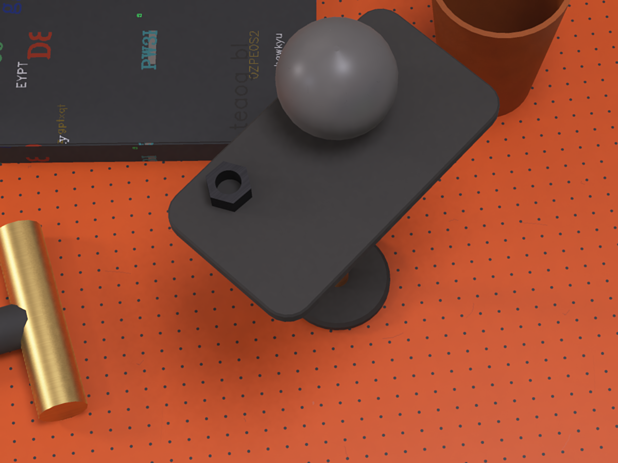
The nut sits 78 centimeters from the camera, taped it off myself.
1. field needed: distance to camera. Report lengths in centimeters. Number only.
78
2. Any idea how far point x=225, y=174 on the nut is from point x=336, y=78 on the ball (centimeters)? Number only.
7.4
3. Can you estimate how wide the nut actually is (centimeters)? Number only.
1.9
